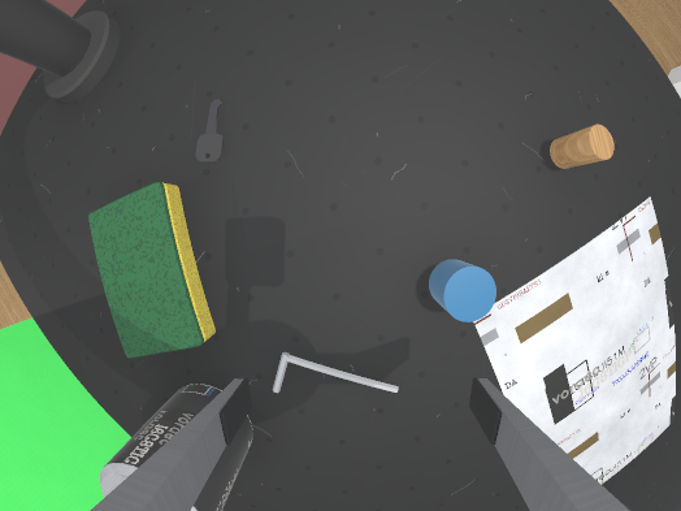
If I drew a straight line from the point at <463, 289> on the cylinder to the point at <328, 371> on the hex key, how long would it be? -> 10.7 centimeters
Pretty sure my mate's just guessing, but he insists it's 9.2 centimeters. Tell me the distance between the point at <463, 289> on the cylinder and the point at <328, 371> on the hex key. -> 10.7 centimeters
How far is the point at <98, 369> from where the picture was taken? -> 22.9 centimeters
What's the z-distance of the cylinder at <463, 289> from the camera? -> 17.2 centimeters
